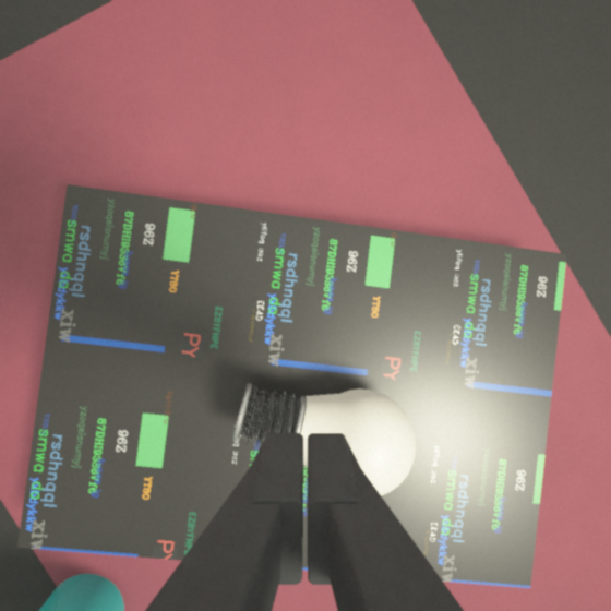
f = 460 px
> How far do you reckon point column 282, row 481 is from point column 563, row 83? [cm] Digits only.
28.4
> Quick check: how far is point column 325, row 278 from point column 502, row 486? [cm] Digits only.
13.5
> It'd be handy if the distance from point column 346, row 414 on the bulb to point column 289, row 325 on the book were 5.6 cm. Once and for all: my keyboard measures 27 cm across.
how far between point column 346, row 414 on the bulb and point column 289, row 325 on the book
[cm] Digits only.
5.5
